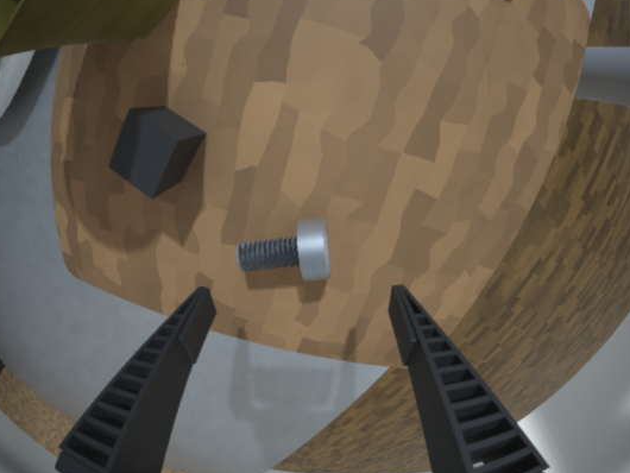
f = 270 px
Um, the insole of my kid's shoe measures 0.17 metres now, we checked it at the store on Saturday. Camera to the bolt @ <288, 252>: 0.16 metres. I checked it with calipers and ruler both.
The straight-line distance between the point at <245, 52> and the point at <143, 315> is 0.26 metres.
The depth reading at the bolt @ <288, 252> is 0.16 metres.
